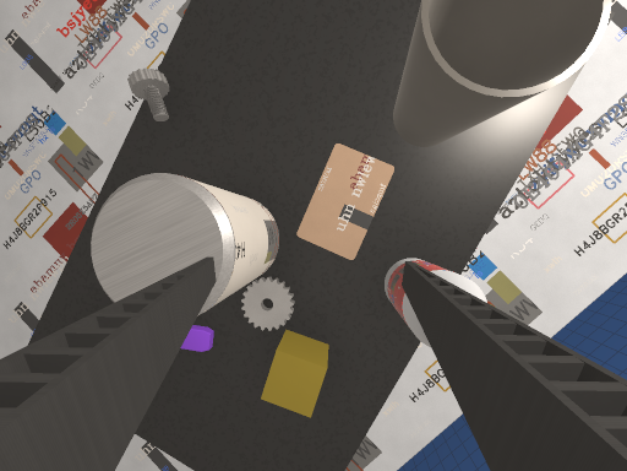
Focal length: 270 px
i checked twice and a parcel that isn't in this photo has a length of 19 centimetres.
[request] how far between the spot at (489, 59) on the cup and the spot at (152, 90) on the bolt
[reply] Approx. 24.8 centimetres.
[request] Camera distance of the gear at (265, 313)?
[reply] Approx. 23 centimetres.
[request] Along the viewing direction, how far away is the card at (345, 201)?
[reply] Approx. 22.7 centimetres.
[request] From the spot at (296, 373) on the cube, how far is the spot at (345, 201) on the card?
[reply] Approx. 13.8 centimetres.
